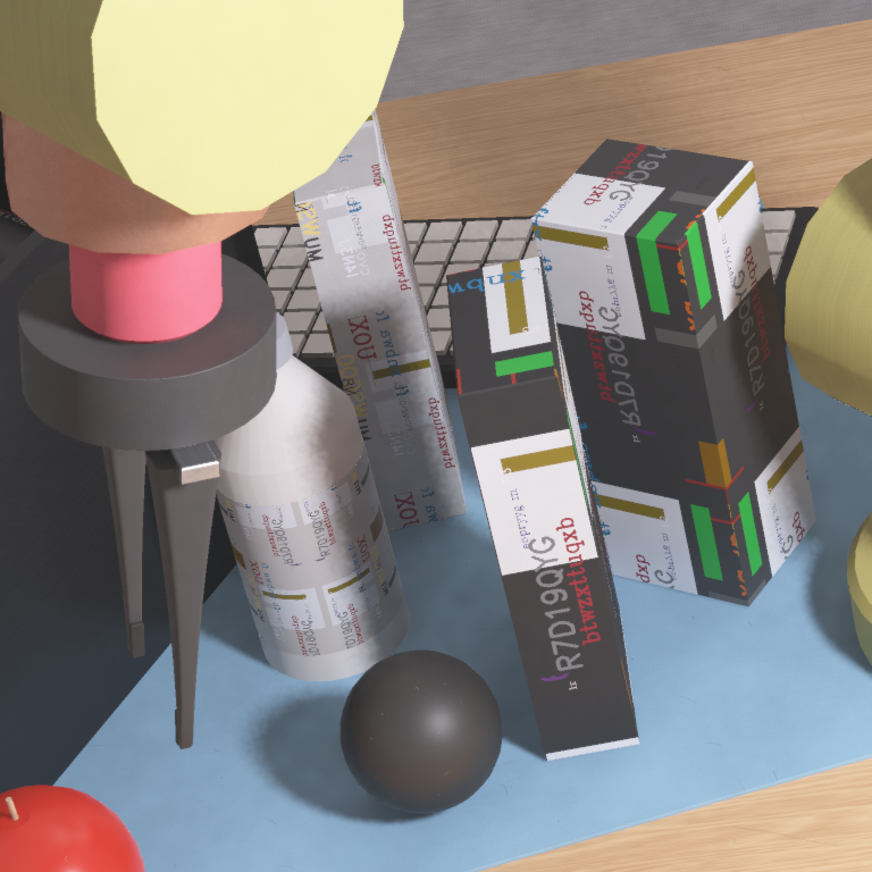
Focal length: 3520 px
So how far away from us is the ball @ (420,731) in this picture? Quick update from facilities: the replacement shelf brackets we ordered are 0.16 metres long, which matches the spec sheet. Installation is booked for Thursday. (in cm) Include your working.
Actual size ≈ 6.6 cm
Opposite edges: (359, 678), (482, 785)
Size in pixels = sqrt((482 - 359)^2 + (785 - 678)^2) = 163 px
Distance from the camera = focal length * actual size / size in pixels = 3520 * 6.6 / 163 = 142.5 cm
